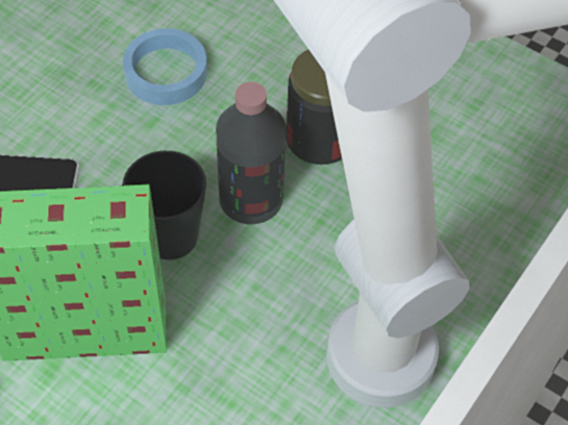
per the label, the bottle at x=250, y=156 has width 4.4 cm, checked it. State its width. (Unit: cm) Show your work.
True span ≈ 4.4 cm, as given
So the width is 4.4 cm.
